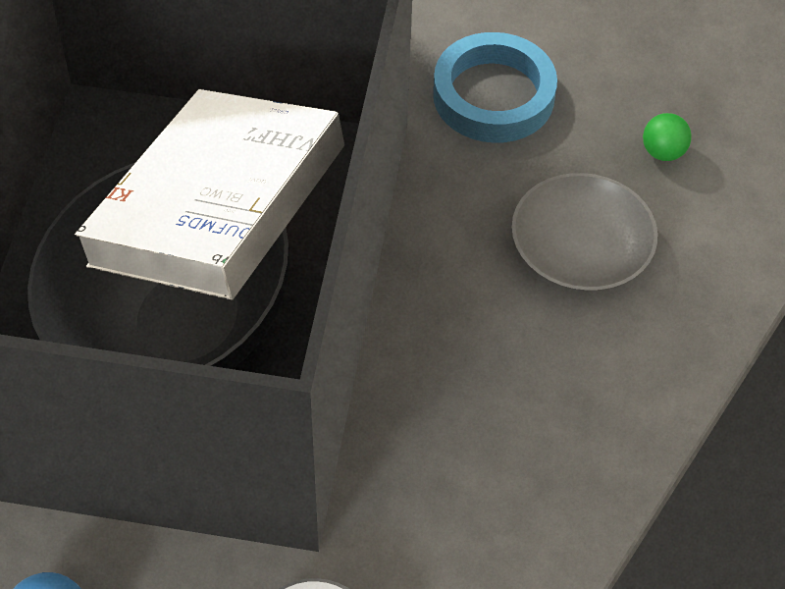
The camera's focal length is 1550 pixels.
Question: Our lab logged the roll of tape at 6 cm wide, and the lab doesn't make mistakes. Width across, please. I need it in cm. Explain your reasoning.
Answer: Real size ≈ 6.0 cm (given)
There's nothing to calculate: the width is 6.0 cm.
